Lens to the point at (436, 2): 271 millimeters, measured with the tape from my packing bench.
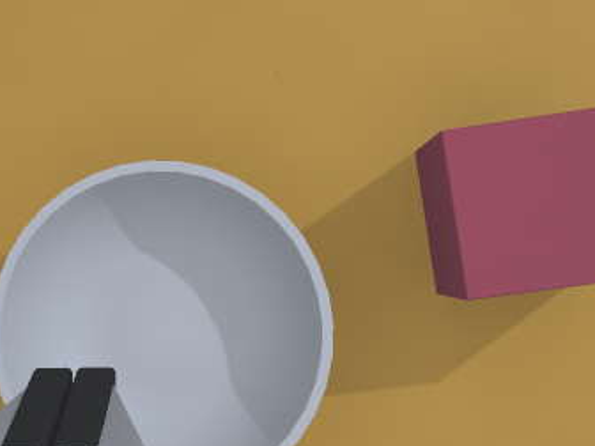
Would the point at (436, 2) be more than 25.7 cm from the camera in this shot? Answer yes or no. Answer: Yes.
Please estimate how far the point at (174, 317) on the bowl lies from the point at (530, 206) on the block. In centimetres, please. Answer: 10.8 cm.
